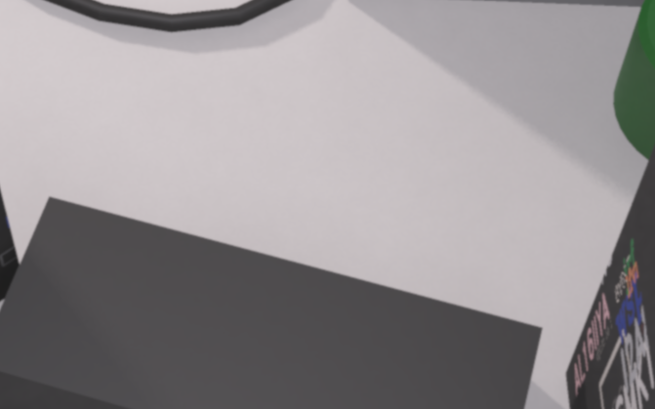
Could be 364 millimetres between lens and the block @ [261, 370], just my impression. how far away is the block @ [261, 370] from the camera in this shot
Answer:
Around 269 millimetres.
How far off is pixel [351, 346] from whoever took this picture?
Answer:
Around 272 millimetres.
